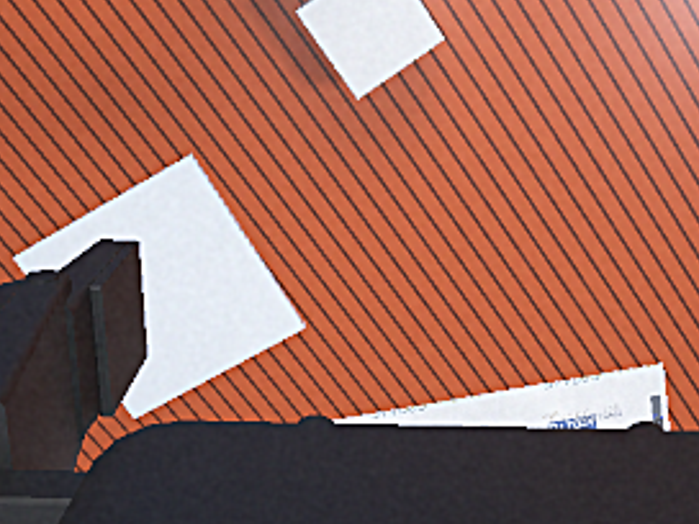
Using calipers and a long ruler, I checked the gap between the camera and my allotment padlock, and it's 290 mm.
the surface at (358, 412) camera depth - 460 mm
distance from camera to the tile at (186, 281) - 430 mm
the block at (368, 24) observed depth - 345 mm
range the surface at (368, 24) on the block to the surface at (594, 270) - 173 mm
